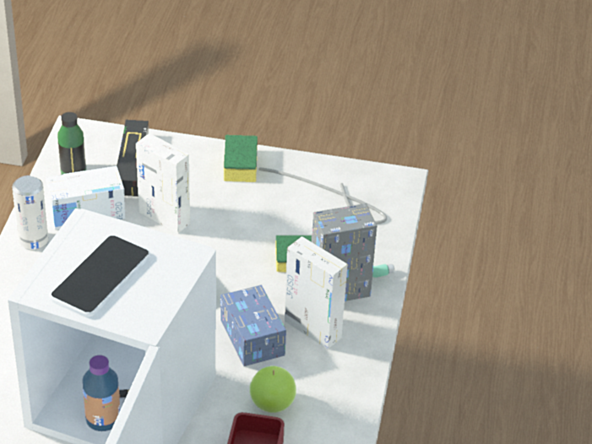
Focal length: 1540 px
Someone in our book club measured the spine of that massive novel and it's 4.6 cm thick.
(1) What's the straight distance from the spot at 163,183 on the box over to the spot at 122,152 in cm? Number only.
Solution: 19
